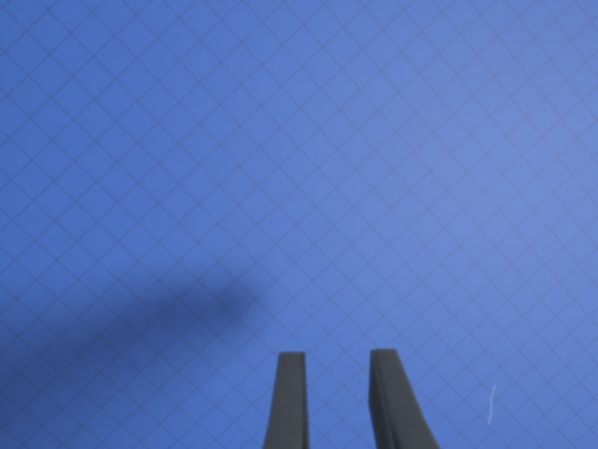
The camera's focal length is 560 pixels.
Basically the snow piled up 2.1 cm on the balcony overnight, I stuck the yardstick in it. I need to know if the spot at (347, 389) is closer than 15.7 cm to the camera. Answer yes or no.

no

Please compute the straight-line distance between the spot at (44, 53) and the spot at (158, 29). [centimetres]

3.5 cm

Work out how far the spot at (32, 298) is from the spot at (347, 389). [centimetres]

11.2 cm

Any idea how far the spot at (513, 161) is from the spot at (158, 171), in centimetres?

12.1 cm

